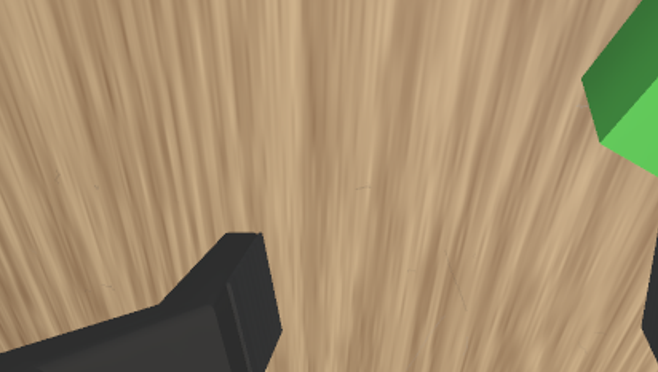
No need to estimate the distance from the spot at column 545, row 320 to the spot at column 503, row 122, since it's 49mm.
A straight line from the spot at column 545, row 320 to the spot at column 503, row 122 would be 49mm long.
